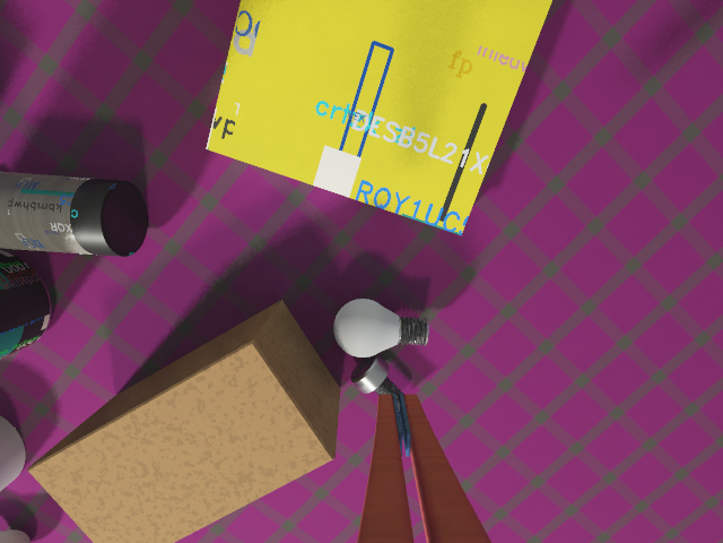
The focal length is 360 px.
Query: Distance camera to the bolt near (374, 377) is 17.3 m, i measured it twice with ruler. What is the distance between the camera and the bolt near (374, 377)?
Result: 17.3 m can't be right. It looks like about 17.3 centimeters.
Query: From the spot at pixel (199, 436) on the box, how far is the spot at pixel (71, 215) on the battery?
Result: 10 centimeters
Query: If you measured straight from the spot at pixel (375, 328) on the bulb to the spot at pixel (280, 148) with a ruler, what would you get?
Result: 8.8 centimeters
